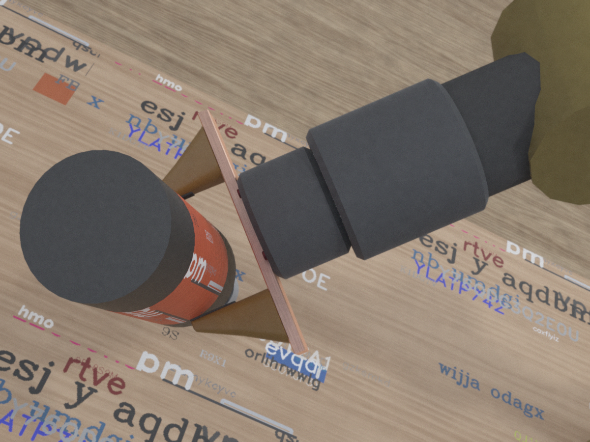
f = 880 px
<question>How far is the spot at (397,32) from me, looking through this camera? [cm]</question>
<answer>263.5</answer>
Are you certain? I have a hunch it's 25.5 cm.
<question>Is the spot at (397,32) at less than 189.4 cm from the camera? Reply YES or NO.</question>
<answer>NO</answer>
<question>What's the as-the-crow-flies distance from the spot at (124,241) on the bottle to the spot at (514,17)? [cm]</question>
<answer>23.5</answer>
